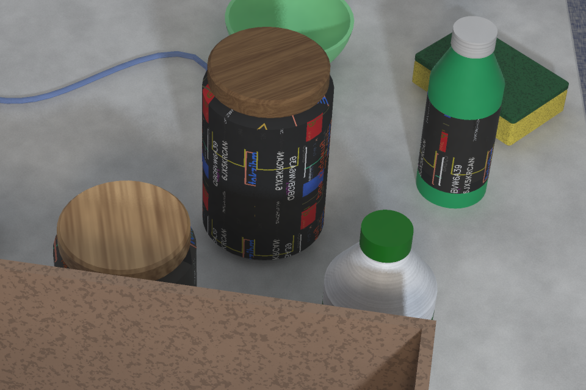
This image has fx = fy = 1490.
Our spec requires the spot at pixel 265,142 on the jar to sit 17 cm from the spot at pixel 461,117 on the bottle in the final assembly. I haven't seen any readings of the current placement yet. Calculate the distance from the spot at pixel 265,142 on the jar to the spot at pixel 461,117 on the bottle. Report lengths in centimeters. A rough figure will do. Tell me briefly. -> My estimate is 15 cm.
